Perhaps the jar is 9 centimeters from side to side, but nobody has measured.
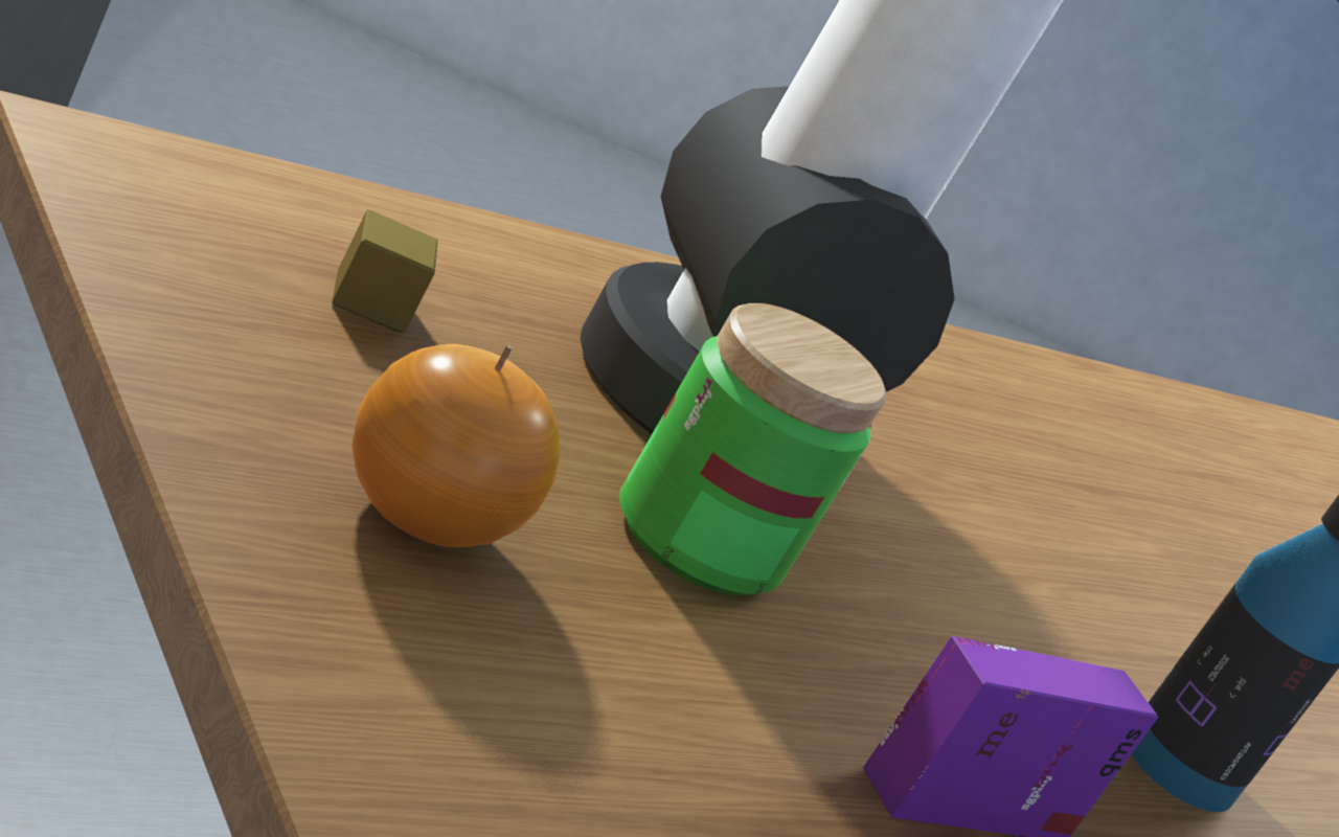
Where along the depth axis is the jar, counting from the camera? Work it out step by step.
Physical span: about 7.5 cm
Endpoints: (671, 403), (831, 499)
Span in the image = sqrt((831 - 671)^2 + (499 - 403)^2) = 187 px
Focal length: about 2210 px
Depth = focal length * physical span / span in the image = 2210 * 7.5 / 187 = 88.6 cm
